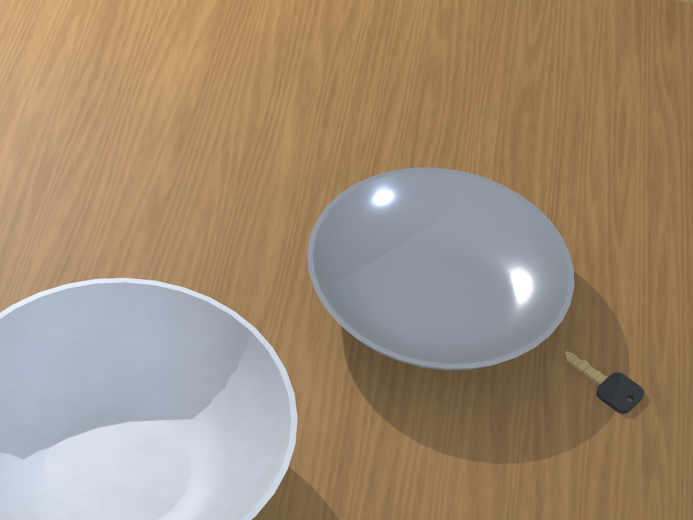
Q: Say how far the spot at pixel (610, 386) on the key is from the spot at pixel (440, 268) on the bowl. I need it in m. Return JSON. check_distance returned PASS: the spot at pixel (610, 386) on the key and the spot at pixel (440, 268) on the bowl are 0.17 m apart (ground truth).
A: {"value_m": 0.17}
